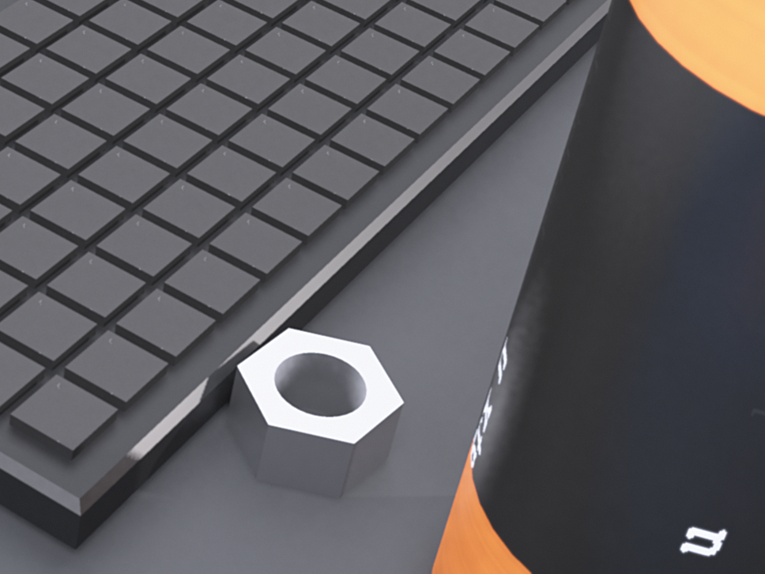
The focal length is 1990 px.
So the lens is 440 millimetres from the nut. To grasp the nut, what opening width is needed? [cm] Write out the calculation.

Depth = 44.0 cm, as given
Edge pixels: (231, 395), (395, 431)
Span in the image = √((395 - 231)² + (431 - 395)²) = 168 px
Real span = depth × span in the image / focal length = 44.0 × 168 / 1990 = 3.7 cm
